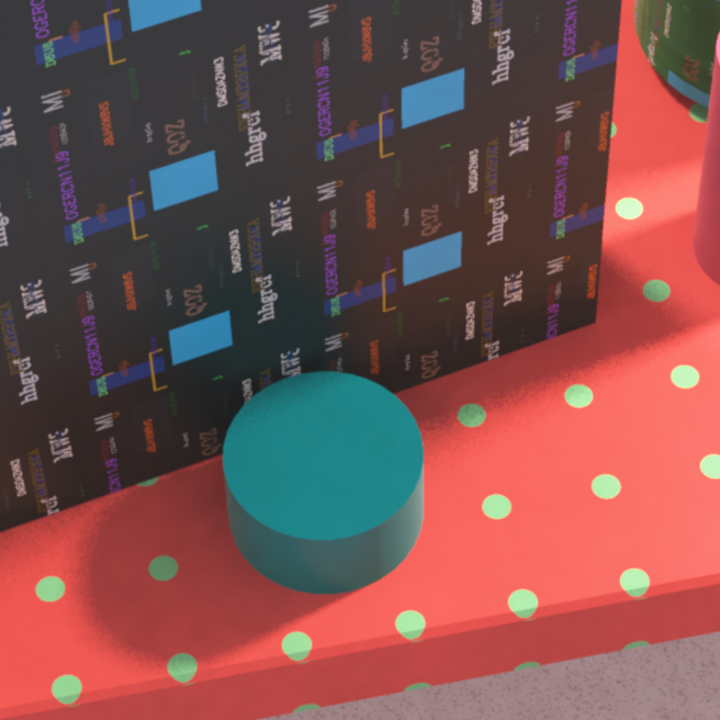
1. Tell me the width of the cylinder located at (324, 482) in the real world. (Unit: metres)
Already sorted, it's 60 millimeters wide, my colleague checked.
0.06 m
